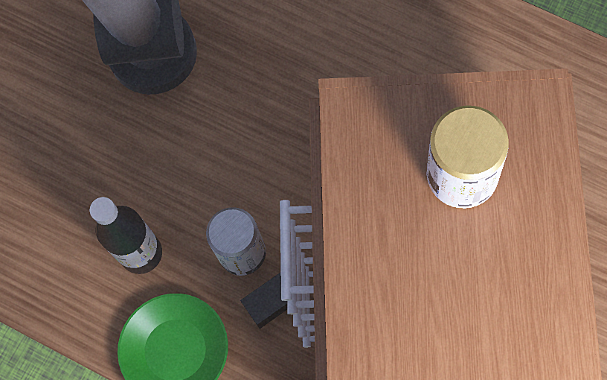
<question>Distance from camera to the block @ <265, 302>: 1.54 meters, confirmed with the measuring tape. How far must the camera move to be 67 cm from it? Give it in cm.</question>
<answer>87 cm</answer>
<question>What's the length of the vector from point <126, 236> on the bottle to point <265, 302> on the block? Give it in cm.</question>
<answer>about 21.2 cm</answer>
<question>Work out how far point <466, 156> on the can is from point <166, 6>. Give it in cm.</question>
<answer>about 61.7 cm</answer>
